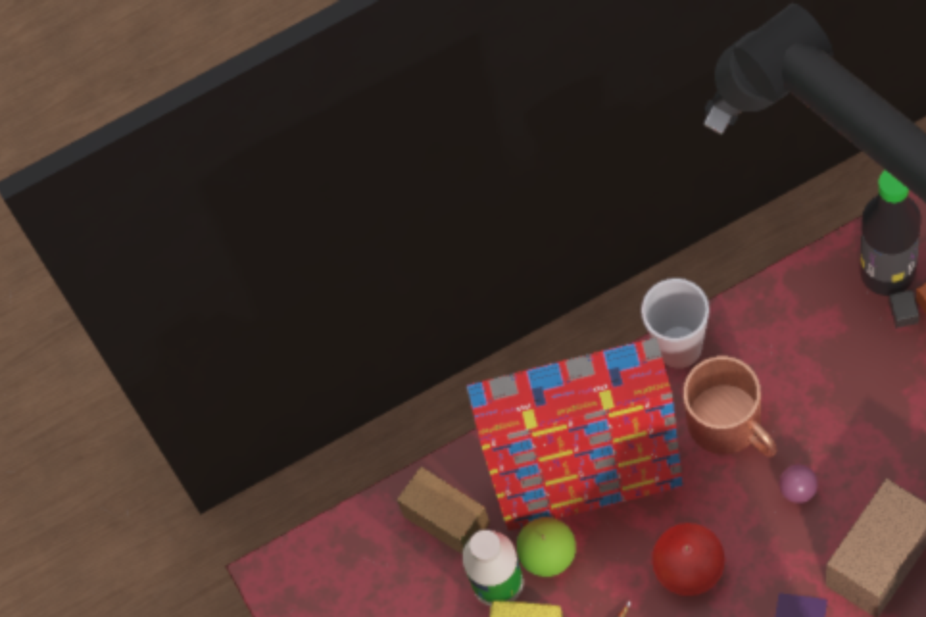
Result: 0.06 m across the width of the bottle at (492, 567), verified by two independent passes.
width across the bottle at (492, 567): 0.06 m.
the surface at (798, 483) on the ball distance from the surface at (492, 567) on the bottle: 0.38 m.
